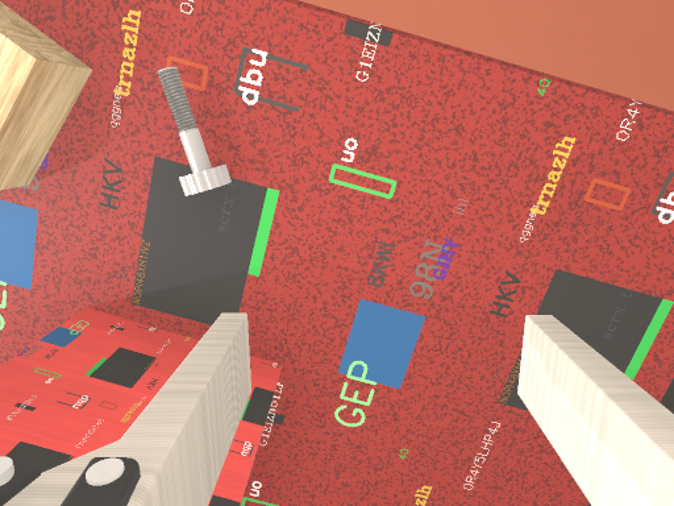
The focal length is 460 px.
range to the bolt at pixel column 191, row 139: 178 mm
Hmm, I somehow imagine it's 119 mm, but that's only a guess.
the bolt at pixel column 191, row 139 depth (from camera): 178 mm
